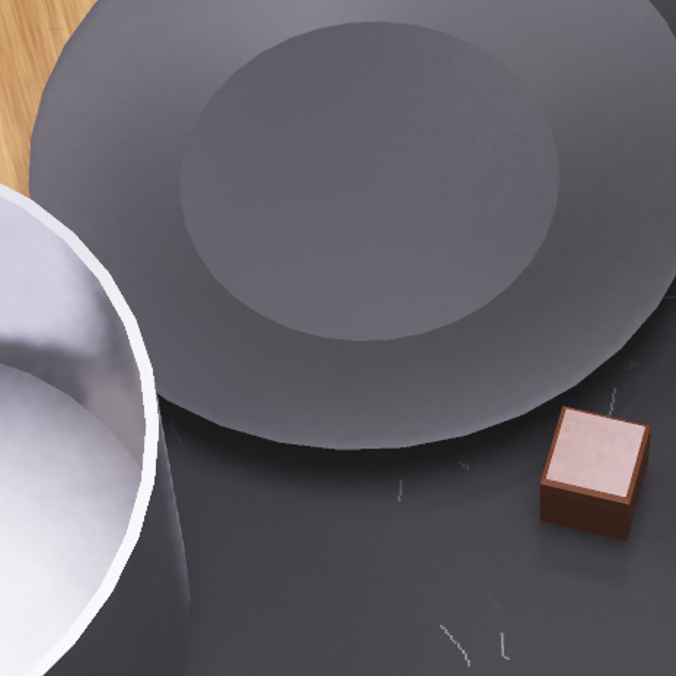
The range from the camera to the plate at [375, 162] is 83 centimeters.
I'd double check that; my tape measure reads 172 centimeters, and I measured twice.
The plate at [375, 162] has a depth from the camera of 172 centimeters.
